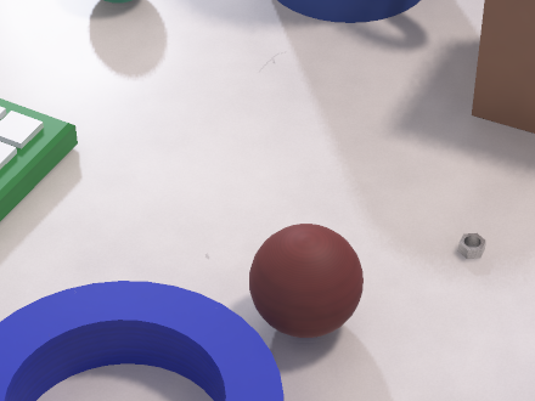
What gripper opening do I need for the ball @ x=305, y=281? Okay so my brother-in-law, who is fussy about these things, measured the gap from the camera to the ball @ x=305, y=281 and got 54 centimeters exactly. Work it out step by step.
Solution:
Distance from the camera ≈ 54.0 cm (given)
Opposite edges: (249, 280), (362, 280)
Size in pixels = 362 − 249 = 113 px
Focal length ≈ 1480 px
Real size = distance from the camera × size in pixels / focal length = 54.0 × 113 / 1480 = 4.1 cm
